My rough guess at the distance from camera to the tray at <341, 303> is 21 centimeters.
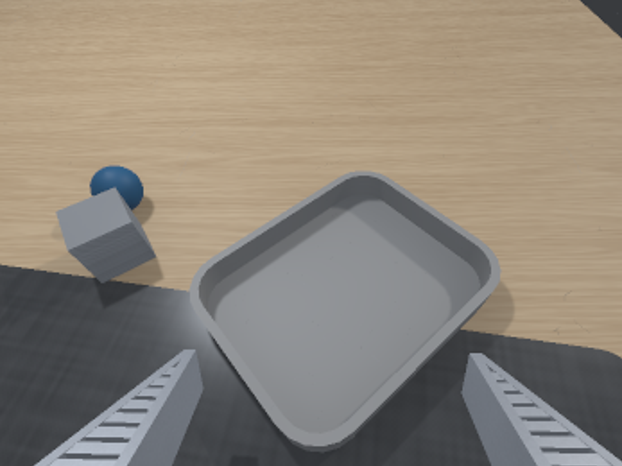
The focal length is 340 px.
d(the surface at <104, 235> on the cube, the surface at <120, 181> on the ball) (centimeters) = 4.3
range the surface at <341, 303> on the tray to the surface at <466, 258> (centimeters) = 6.7
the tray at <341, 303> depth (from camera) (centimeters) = 16
